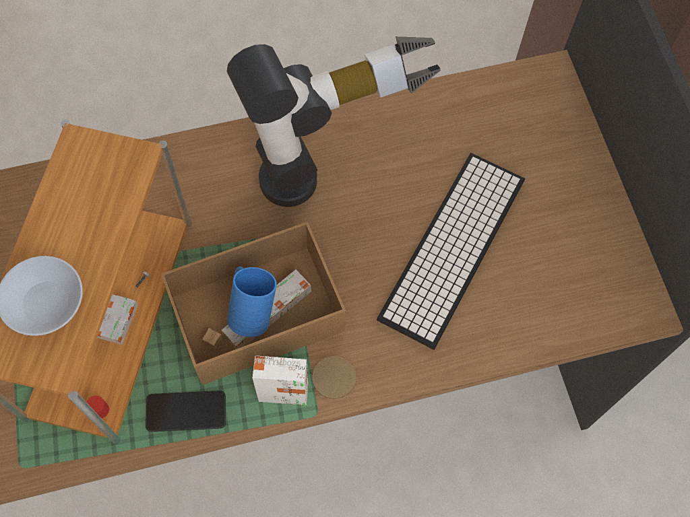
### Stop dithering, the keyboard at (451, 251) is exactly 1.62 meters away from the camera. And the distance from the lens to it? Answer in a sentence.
The stated value is 1.62 meters.

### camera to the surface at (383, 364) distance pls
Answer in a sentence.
It's 1.55 meters away.

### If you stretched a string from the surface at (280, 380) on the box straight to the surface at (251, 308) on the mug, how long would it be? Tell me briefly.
0.13 meters

